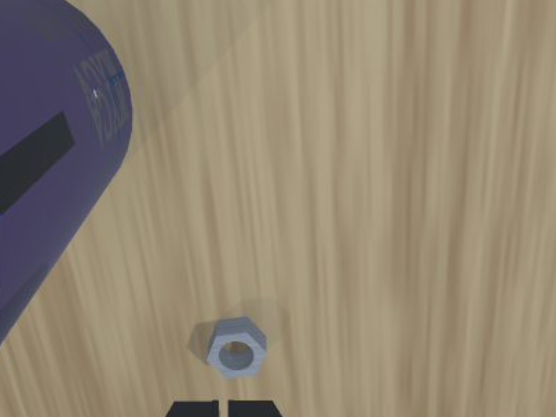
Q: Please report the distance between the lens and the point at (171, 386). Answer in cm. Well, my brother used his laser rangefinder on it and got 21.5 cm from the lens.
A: 21.5
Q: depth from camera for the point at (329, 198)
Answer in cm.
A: 18.7
